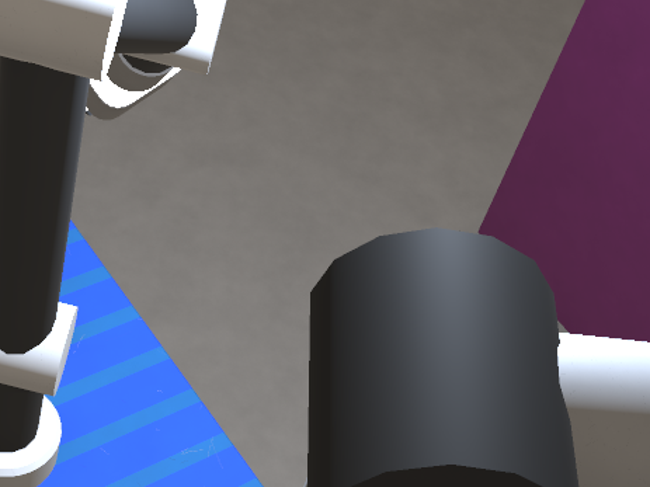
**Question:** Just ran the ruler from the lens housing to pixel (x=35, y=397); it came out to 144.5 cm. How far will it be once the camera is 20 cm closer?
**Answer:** 124.5 cm

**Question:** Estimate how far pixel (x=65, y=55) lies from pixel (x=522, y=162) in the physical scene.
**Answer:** 222.4 cm

